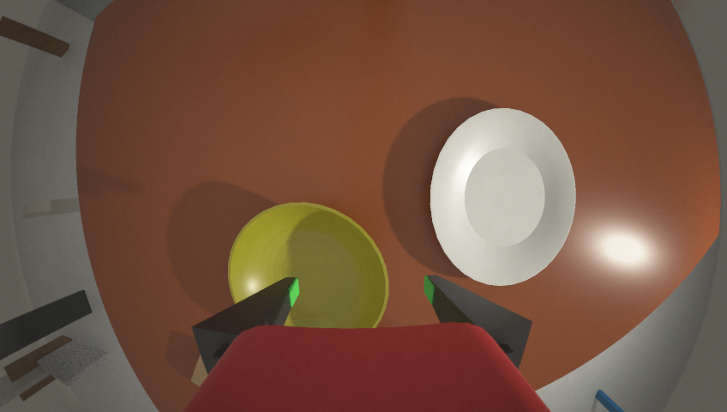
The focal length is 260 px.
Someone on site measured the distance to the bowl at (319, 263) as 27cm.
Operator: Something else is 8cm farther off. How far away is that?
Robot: That comes to 35cm.
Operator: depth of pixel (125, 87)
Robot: The depth is 25.9cm.
